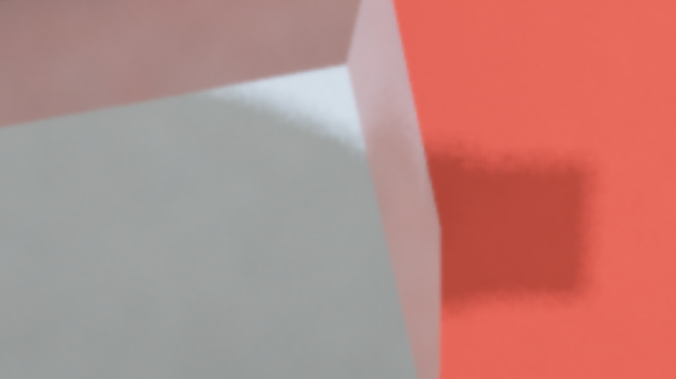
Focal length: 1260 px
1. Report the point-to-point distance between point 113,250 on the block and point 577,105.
~3.1 in
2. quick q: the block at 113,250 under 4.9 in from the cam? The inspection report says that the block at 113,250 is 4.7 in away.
yep
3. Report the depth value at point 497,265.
Depth: 7.1 in.
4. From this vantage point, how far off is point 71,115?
The camera is 4.5 in from point 71,115.
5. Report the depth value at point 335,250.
The camera is 4.6 in from point 335,250.
